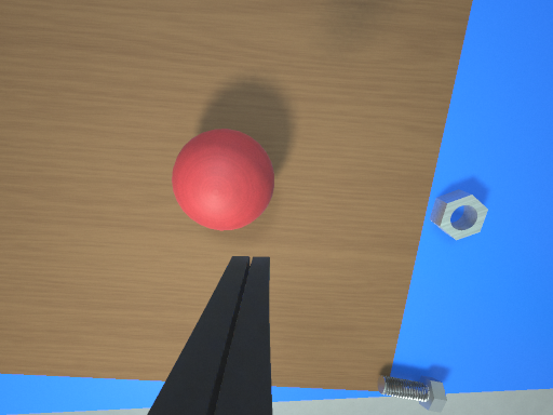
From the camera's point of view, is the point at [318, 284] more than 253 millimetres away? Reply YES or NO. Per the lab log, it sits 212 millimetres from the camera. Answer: NO
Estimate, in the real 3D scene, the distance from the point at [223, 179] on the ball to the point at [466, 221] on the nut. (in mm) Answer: 157 millimetres
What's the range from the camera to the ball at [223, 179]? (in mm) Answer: 136 millimetres
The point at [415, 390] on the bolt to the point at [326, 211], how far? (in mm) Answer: 151 millimetres
